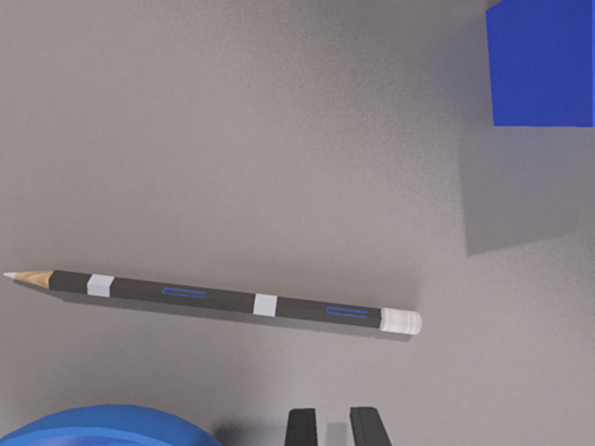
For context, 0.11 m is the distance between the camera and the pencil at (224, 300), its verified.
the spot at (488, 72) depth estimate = 0.1 m
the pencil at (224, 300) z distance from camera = 0.11 m
